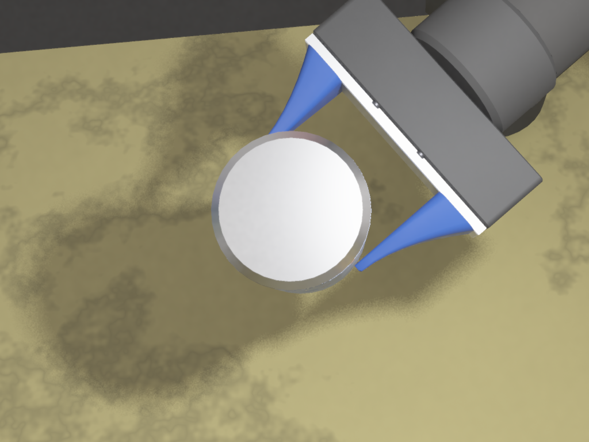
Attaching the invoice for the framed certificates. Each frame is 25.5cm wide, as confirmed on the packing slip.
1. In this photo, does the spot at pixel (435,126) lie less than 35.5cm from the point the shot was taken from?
Nope.
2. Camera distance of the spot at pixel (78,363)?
~69.3cm.
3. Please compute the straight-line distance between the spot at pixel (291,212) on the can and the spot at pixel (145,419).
~29.2cm.
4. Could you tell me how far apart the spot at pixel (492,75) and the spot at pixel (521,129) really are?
~34.5cm.
